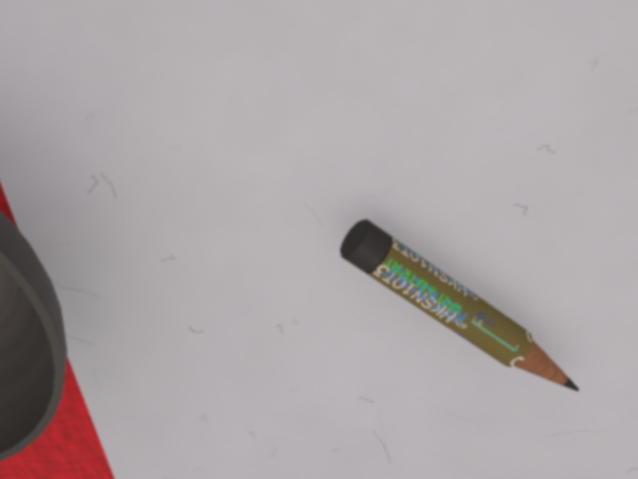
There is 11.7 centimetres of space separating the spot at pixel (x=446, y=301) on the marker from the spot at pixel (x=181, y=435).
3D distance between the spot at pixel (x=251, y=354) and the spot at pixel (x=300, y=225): 5.5 centimetres
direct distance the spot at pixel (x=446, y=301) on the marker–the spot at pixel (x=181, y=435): 11.7 centimetres
